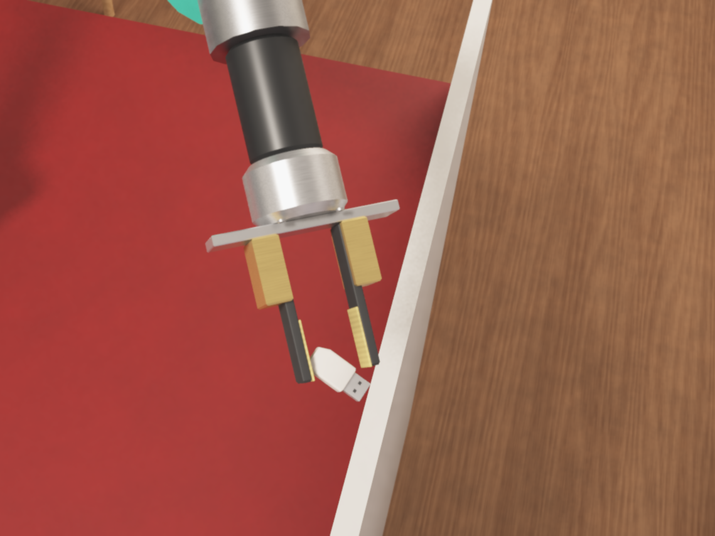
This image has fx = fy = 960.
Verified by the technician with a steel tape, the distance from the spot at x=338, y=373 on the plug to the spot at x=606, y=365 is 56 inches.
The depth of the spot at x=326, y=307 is 35 inches.
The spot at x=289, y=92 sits 18 inches from the camera.
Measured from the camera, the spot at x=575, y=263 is 77 inches away.
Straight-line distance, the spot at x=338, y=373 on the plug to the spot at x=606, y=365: 56 inches.
